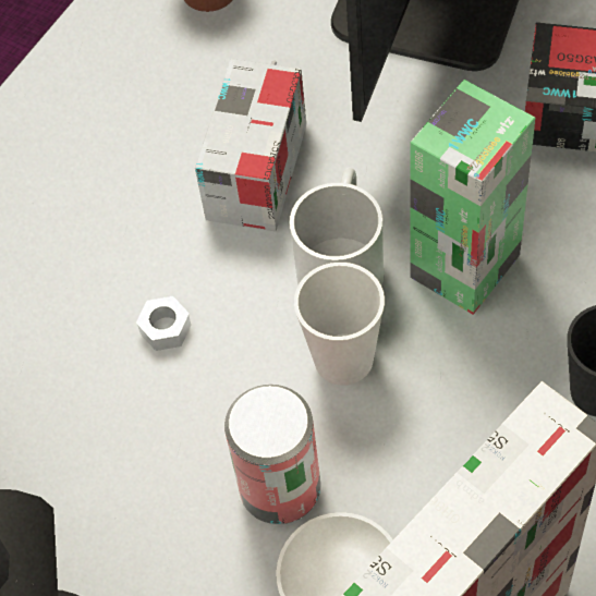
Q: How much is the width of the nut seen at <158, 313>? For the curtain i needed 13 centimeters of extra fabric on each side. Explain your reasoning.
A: Depth ≈ 128.6 cm
Endpoints: (138, 328), (188, 318)
Size in the image = √((188 - 138)² + (328 - 318)²) = 51 px
Focal length ≈ 1510 px
Actual size = depth · size in the image / focal length = 128.6 · 51 / 1510 = 4.3 cm
